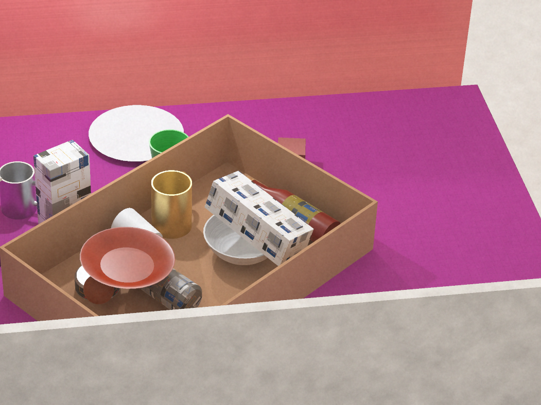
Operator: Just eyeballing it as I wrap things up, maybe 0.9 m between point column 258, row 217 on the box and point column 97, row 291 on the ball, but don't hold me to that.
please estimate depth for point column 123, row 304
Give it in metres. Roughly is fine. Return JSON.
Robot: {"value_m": 2.9}
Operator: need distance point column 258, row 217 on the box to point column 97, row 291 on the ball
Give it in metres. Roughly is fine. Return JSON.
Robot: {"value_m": 0.3}
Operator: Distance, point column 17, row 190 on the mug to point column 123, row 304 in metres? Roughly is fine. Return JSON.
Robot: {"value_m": 0.3}
